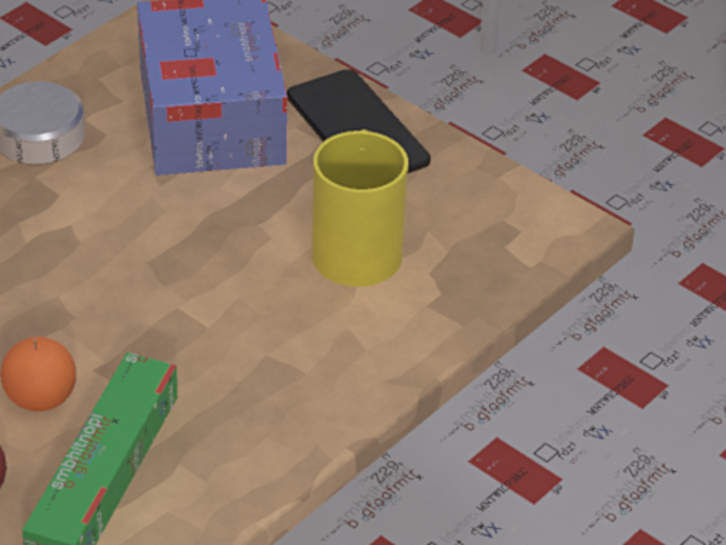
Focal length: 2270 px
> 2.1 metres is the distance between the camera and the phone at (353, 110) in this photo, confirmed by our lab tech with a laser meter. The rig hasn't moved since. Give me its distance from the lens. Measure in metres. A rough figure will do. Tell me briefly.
According to the information above, 2.1 metres.
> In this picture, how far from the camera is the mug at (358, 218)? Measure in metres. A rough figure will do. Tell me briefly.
1.9 metres.
